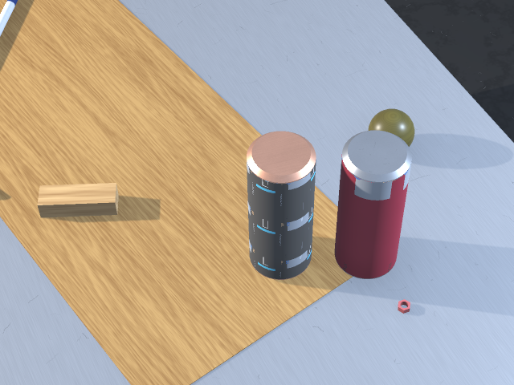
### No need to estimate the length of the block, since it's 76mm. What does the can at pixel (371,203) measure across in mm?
55

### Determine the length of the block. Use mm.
76

